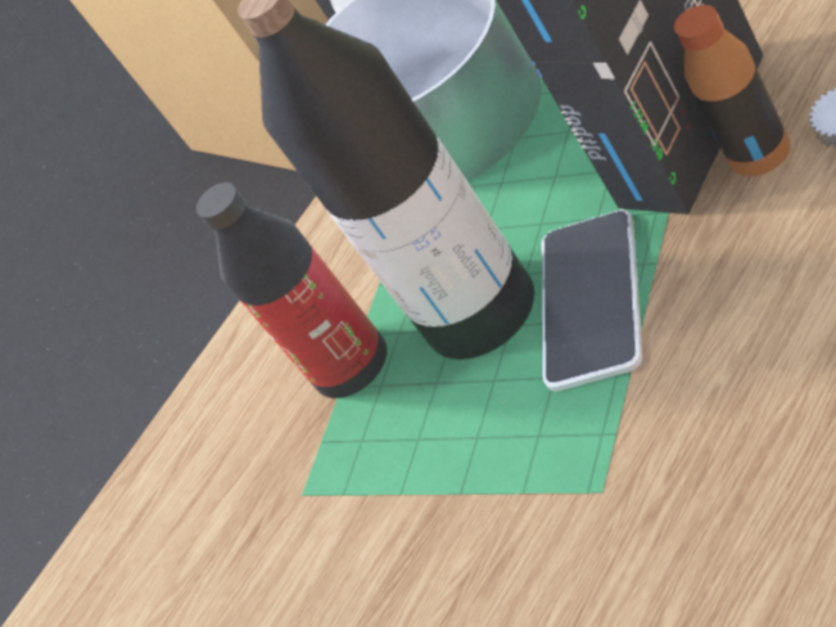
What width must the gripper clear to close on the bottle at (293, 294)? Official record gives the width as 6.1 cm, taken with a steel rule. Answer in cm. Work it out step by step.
True size = 6.1 cm (from the question)
Answer: 6.1 cm
